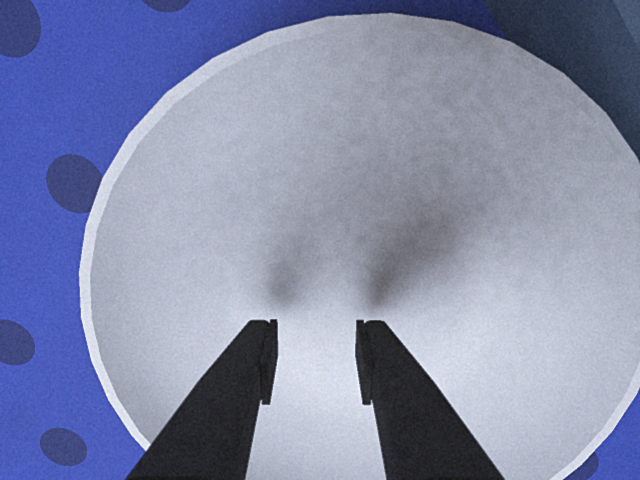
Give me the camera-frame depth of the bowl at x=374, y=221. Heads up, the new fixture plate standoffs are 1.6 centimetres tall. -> 13.2 centimetres
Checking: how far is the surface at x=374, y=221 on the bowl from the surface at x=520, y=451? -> 9 centimetres
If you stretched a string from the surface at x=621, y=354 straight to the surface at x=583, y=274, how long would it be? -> 2.5 centimetres
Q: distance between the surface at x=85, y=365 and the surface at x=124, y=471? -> 5.4 centimetres
